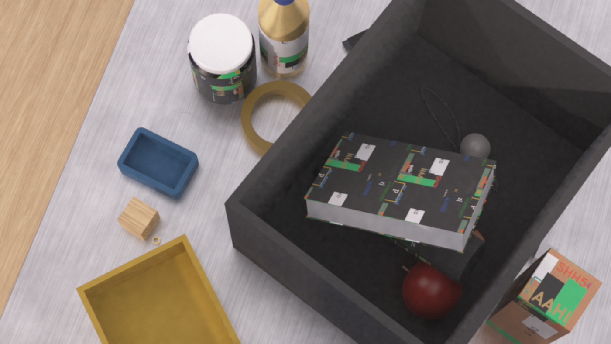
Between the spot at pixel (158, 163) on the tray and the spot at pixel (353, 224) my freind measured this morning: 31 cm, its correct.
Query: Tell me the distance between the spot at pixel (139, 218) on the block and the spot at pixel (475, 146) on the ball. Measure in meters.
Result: approximately 0.45 metres
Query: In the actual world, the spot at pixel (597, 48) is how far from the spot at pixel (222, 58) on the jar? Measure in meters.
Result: approximately 0.54 metres
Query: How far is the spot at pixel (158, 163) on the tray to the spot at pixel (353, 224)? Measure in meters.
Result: 0.31 metres
